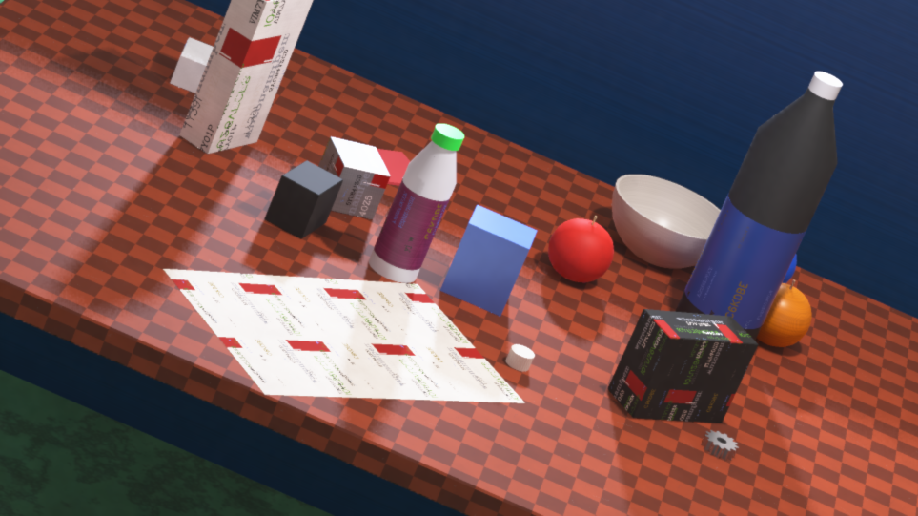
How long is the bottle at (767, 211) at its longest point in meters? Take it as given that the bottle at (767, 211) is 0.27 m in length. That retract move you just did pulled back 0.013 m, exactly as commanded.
Based on your figure, 0.27 m.
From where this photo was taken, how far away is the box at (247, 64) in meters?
The camera is 3.29 m from the box at (247, 64).
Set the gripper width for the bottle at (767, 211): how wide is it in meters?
0.08 m
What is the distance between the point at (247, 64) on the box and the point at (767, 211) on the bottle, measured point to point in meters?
It comes to 0.54 m.
